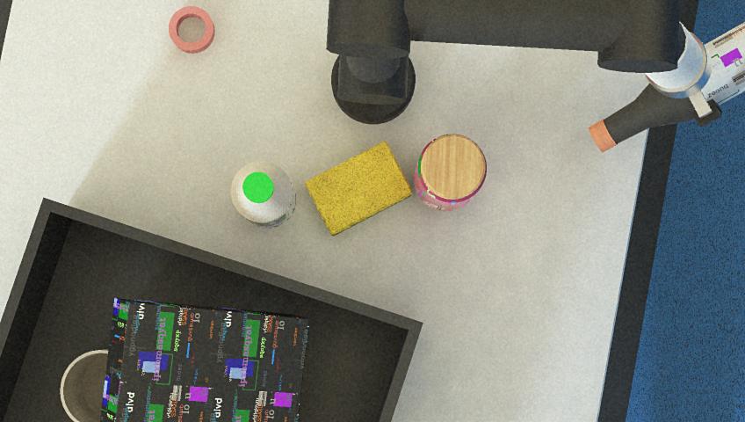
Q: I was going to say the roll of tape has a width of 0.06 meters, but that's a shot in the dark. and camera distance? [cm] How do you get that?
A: Real size ≈ 4.6 cm
Endpoints: (172, 39), (211, 19)
Apparent size = √((211 - 172)² + (39 - 19)²) = 44 px
Focal length ≈ 1560 px
Depth = focal length · real size / apparent size = 1560 · 4.6 / 44 = 163.1 cm
